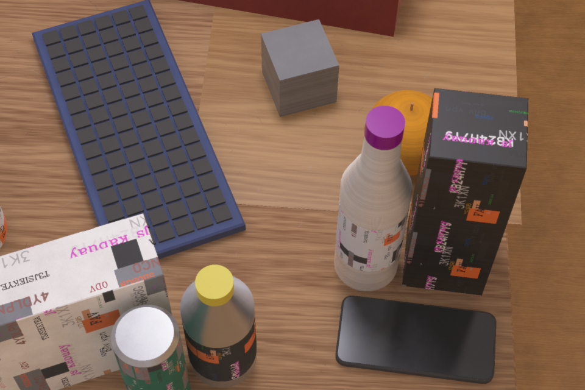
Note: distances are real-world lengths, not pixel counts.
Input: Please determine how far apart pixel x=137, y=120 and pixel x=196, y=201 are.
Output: About 113 millimetres
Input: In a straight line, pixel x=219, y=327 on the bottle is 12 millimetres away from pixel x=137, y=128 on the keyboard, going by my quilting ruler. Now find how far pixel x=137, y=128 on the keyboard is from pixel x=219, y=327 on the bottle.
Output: That 12 millimetres doesn't fit this picture. I'd estimate 292 millimetres.
